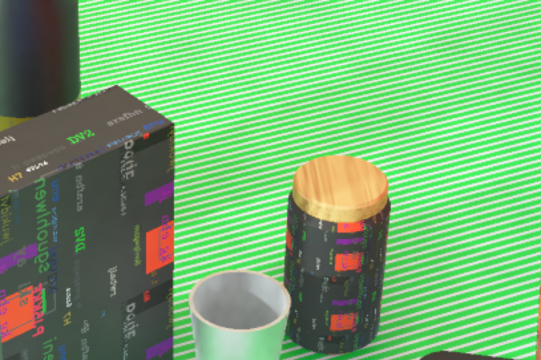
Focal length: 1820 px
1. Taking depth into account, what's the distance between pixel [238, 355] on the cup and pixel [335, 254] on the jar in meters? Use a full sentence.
From pixel [238, 355] on the cup to pixel [335, 254] on the jar it is 0.11 m.
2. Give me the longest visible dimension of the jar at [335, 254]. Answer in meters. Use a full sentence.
The longest visible dimension of the jar at [335, 254] is 0.15 m.
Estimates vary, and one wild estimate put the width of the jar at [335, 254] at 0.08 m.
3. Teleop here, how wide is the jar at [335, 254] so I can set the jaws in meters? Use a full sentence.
For the jar at [335, 254], the width is 0.07 m.
